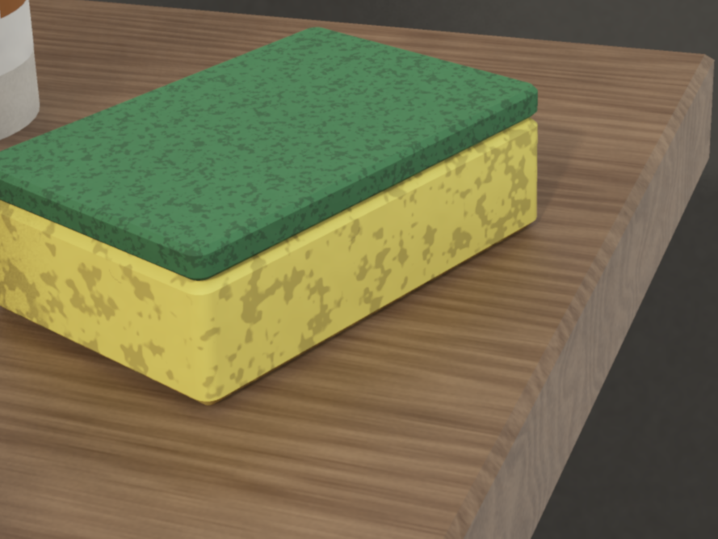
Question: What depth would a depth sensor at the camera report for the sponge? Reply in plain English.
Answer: Roughly 301 mm from the viewpoint.

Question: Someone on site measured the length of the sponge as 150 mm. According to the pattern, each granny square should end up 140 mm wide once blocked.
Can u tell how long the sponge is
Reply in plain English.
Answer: 150 mm, going by the figure you gave.

